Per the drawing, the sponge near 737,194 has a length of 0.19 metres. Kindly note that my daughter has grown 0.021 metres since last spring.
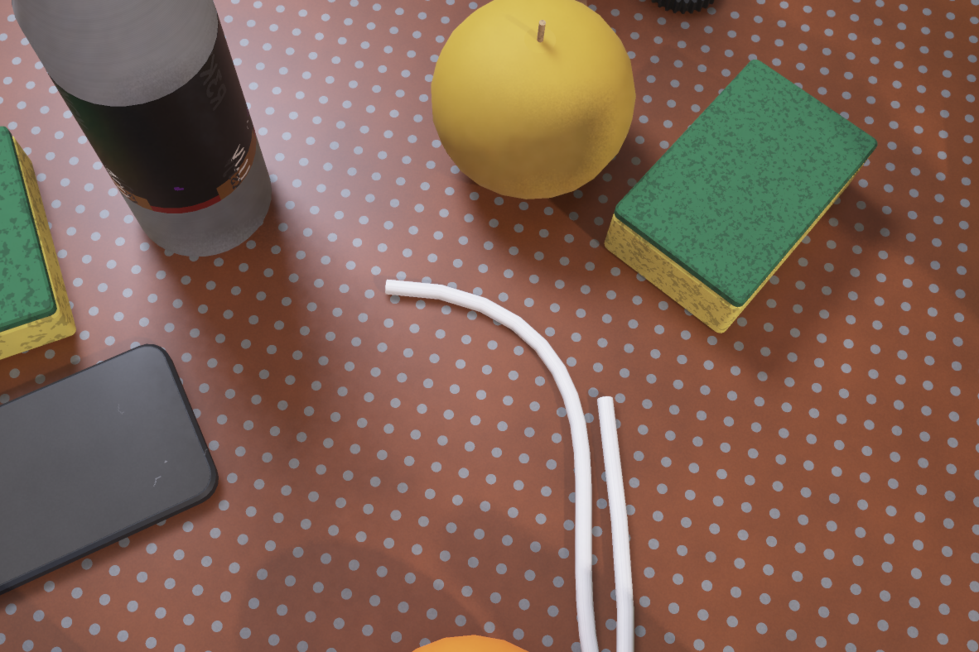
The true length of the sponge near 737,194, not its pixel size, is 0.19 metres.
